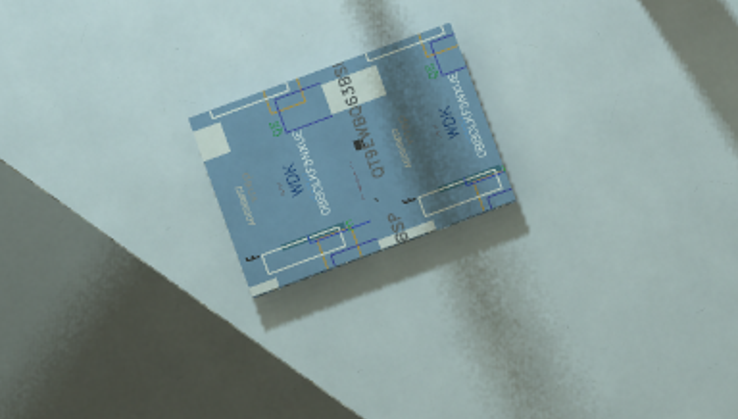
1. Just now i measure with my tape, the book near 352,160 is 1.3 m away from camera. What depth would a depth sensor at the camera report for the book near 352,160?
The depth is 1.3 m.
